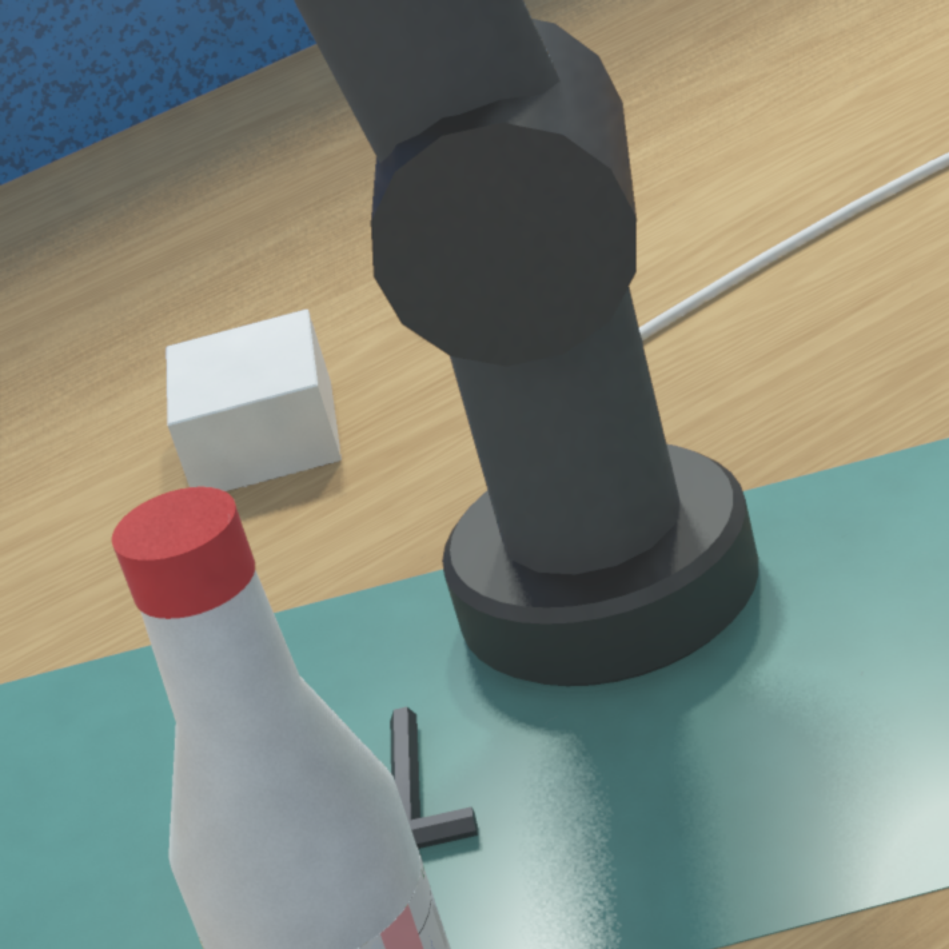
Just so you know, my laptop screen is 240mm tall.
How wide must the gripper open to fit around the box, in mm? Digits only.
72
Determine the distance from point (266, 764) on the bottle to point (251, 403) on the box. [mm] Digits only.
455
